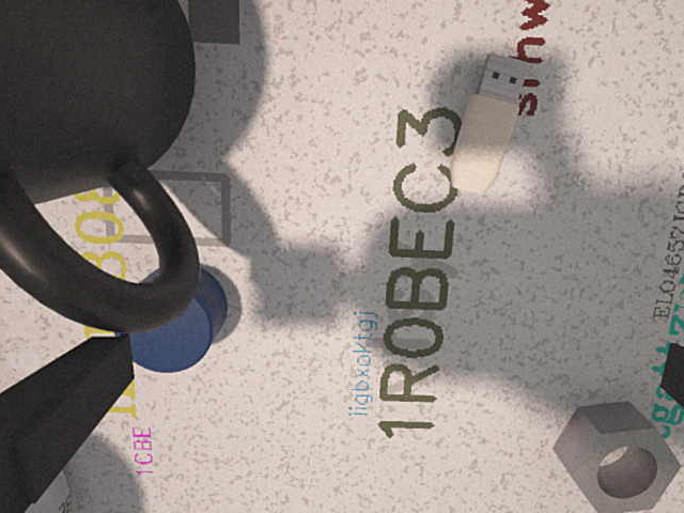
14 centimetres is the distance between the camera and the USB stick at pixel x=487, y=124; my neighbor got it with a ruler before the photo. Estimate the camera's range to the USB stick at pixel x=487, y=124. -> 14 centimetres
